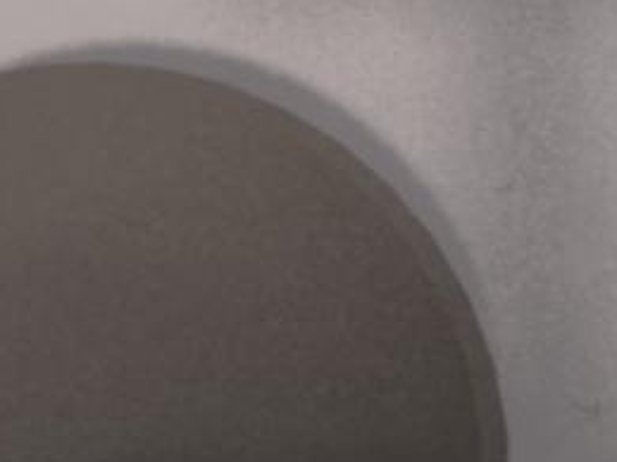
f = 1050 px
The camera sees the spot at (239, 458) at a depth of 131 millimetres.
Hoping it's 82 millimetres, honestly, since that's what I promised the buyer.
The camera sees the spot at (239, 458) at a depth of 131 millimetres.
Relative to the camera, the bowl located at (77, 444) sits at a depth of 129 millimetres.
